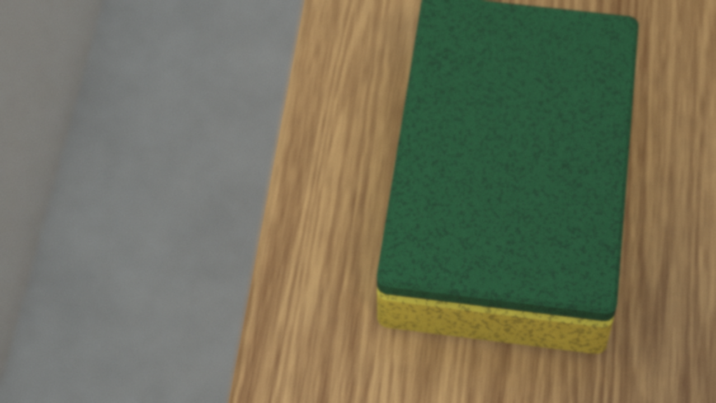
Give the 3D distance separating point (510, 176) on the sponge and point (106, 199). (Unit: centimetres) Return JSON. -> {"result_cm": 94.5}
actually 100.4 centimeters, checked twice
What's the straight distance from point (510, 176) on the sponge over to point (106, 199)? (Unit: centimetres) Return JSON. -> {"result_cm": 100.4}
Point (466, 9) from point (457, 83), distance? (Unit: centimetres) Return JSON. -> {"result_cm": 2.5}
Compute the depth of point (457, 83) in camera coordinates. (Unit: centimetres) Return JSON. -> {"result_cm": 44.2}
